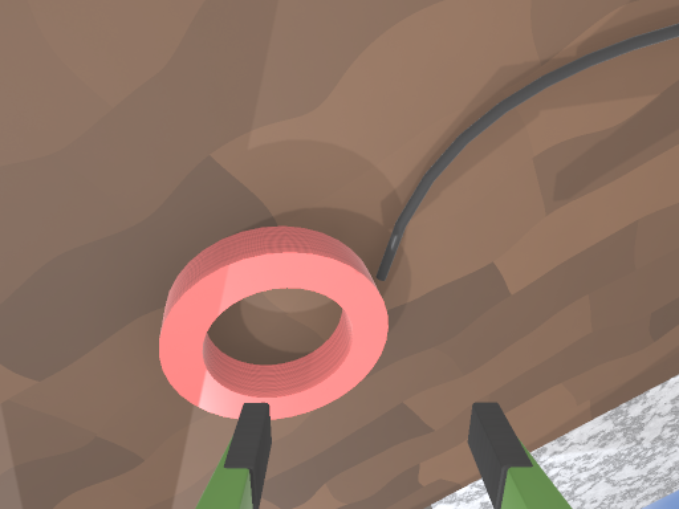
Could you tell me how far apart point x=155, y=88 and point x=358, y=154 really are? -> approximately 3.4 inches
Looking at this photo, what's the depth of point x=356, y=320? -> approximately 8.2 inches
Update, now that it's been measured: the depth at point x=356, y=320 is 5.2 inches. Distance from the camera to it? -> 5.2 inches
